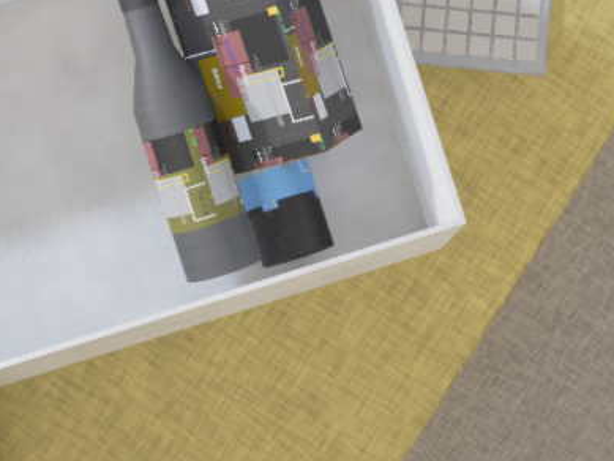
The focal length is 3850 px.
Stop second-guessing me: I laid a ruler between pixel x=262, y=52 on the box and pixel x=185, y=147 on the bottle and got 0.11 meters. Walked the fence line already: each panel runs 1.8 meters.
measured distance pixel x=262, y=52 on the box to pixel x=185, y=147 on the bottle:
0.11 meters
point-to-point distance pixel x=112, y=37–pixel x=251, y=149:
0.23 meters
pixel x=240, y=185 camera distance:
3.59 meters
